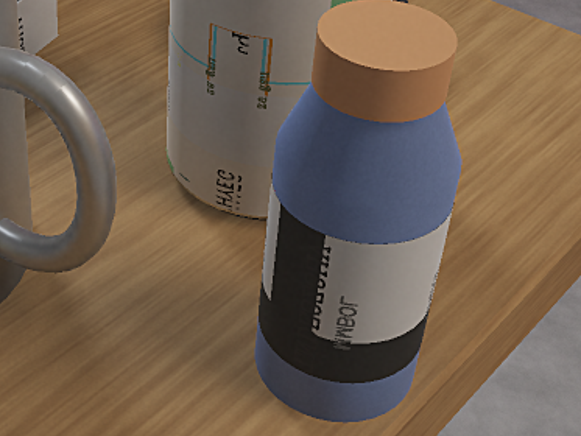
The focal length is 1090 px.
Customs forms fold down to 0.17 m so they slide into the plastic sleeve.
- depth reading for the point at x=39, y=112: 0.38 m.
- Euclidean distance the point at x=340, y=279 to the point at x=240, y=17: 0.08 m.
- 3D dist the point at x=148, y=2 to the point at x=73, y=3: 0.03 m.
